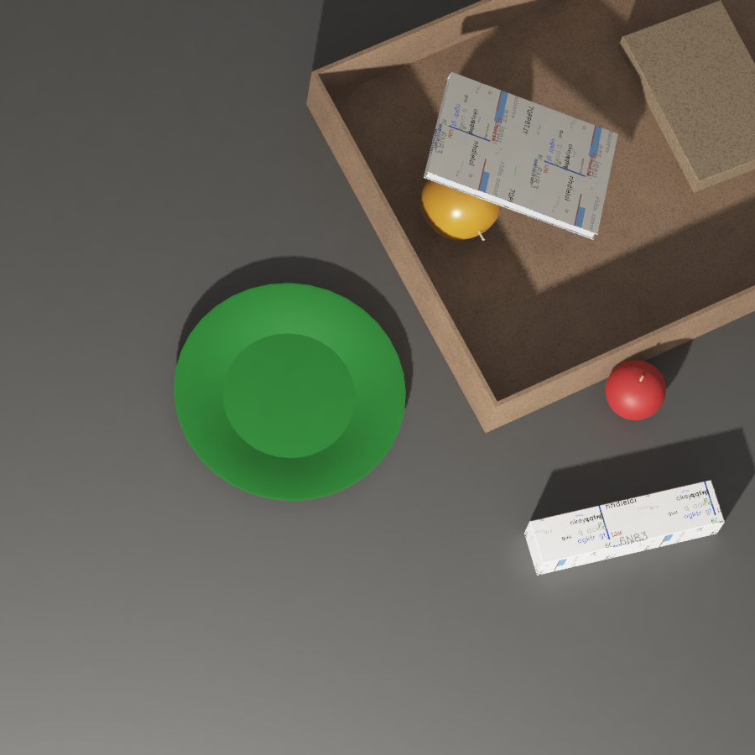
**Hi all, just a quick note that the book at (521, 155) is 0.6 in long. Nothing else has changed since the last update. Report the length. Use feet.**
About 0.6 ft, going by the photo. Is 0.6 in a typo?

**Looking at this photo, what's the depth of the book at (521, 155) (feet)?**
I'd estimate 9.9 ft.

